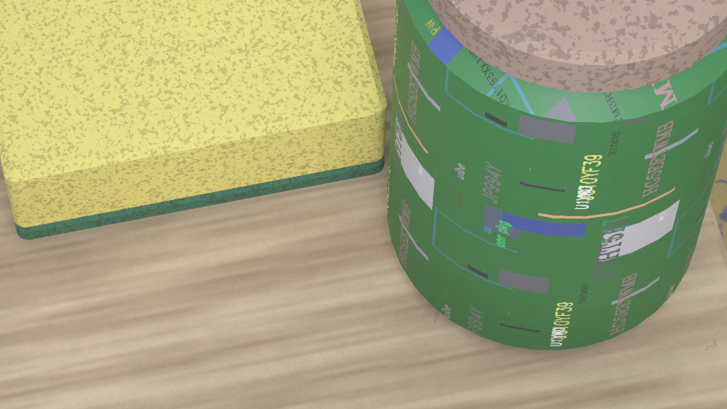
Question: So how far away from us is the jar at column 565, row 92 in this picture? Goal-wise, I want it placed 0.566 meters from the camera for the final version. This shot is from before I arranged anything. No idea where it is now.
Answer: Around 0.54 meters.

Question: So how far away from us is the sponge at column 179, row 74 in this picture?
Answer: Depth: 0.647 meters.

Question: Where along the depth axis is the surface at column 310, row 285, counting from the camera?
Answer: I'd estimate 0.658 meters.

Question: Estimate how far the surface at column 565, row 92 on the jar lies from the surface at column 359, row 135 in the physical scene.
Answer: approx 0.12 meters

